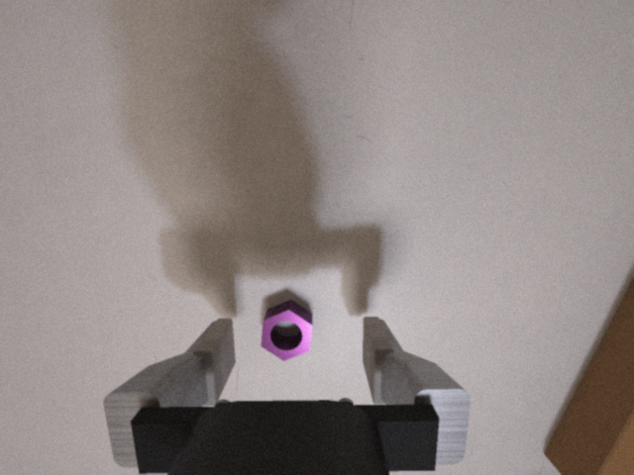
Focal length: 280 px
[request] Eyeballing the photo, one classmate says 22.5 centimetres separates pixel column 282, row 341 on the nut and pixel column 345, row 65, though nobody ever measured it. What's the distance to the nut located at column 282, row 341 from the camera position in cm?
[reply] About 15.4 centimetres.
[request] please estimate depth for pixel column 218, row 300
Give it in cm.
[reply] About 15.5 centimetres.
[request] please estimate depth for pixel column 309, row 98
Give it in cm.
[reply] About 13.5 centimetres.
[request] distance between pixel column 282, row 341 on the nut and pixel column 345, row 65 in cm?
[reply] About 14.6 centimetres.
